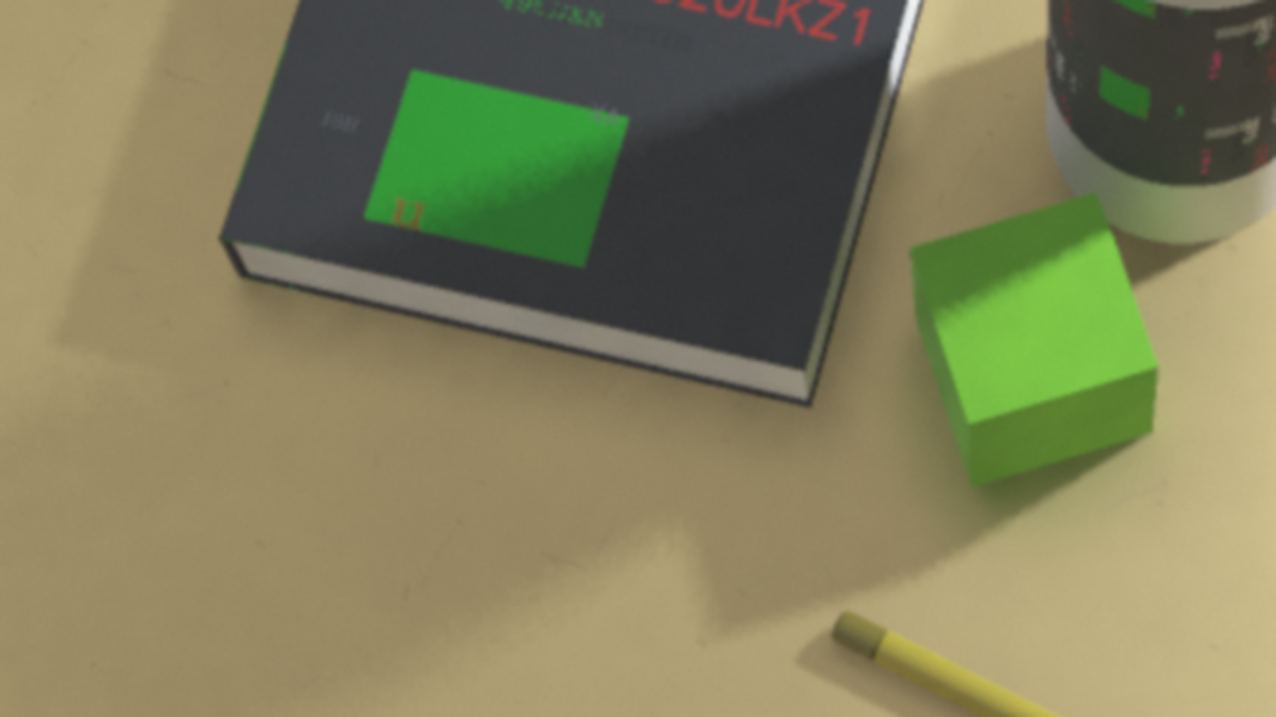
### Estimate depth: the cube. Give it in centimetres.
99.9 centimeters

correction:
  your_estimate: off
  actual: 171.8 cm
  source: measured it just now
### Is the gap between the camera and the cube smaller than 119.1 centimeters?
nope

